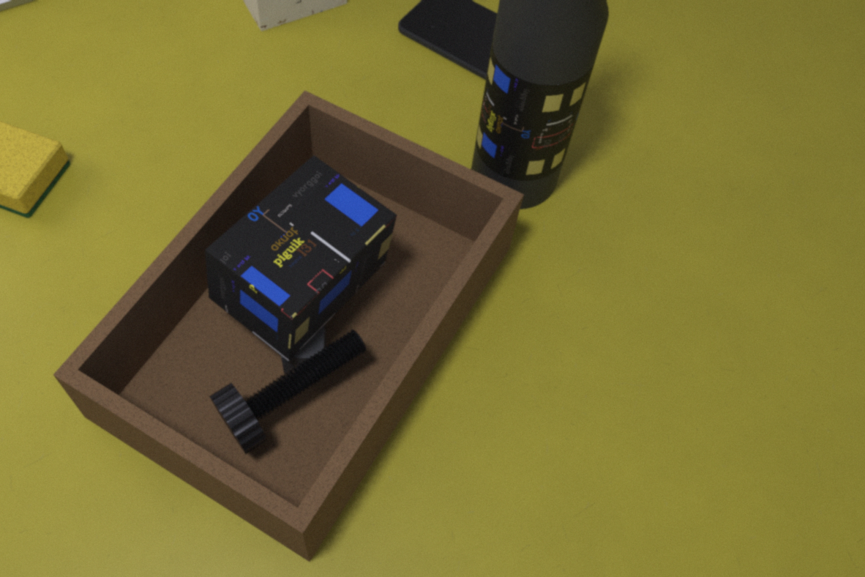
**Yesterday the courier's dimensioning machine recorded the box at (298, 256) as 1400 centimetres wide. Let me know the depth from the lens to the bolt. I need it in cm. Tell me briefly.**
Estimated at 60.3 centimetres.

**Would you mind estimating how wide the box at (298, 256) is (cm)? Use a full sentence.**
Roughly 13 centimetres. The 1400 centimetres figure must have the wrong number or unit.

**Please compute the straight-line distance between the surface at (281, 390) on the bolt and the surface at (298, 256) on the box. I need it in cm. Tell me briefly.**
Approximately 9.6 centimetres.

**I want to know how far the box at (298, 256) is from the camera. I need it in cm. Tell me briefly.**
58.8 centimetres, roughly.

